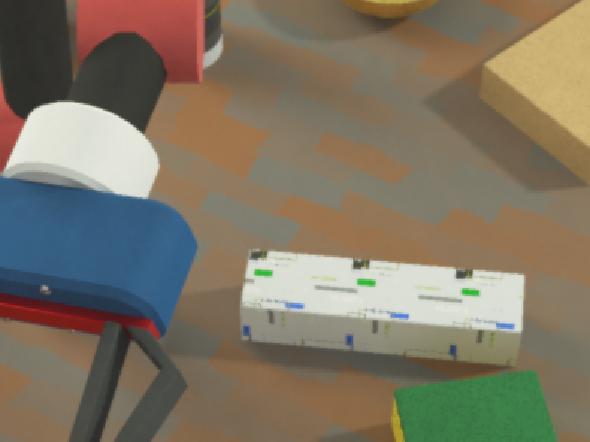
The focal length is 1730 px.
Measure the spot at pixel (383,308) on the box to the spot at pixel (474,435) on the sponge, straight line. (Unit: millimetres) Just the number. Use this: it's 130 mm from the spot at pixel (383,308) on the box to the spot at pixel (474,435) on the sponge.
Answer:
130
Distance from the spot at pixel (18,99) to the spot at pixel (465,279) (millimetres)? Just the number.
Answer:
372
